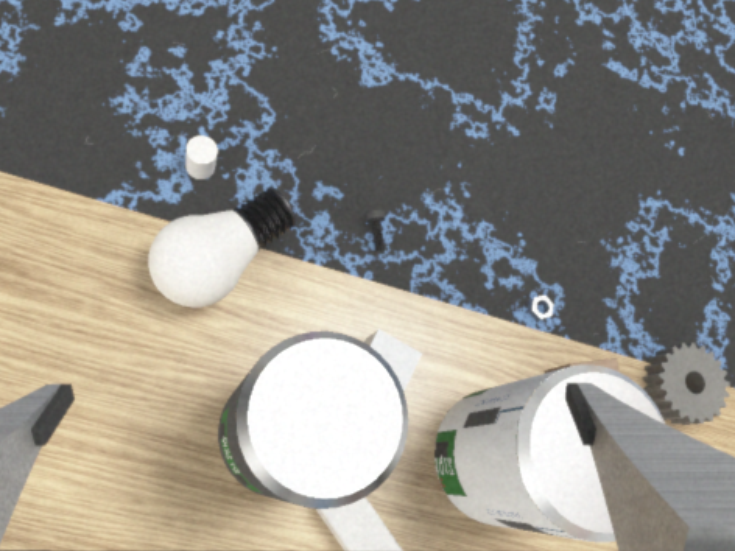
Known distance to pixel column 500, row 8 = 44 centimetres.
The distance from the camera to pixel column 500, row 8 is 44 centimetres.
